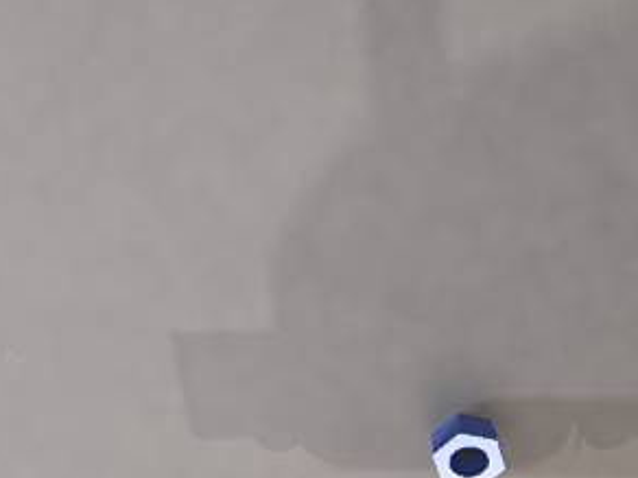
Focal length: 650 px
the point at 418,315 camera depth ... 149 mm.
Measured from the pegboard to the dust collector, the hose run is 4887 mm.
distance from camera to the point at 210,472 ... 174 mm.
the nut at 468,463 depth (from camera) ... 160 mm.
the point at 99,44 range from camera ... 135 mm.
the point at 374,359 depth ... 155 mm.
